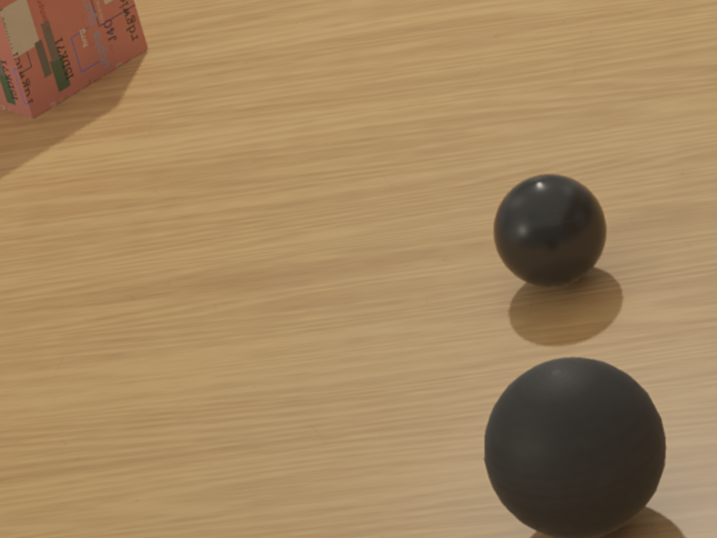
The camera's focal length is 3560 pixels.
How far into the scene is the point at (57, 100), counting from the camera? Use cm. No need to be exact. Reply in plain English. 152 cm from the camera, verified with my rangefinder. The depth is 152 cm.
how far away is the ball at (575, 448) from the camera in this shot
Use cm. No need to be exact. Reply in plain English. It's 111 cm away.
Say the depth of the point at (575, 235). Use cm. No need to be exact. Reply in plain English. It's 126 cm away.
